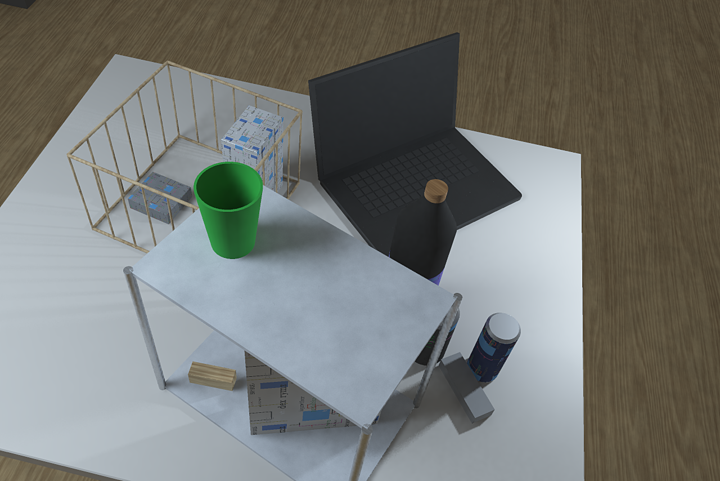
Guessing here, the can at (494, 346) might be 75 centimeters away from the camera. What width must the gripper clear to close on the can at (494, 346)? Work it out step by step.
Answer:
Depth: about 99.6 cm
Edge pixels: (477, 339), (508, 355)
Size in the image = sqrt((508 - 477)^2 + (355 - 339)^2) = 35 px
Focal length: about 660 px
Real size = depth * size in the image / focal length = 99.6 * 35 / 660 = 5.3 cm
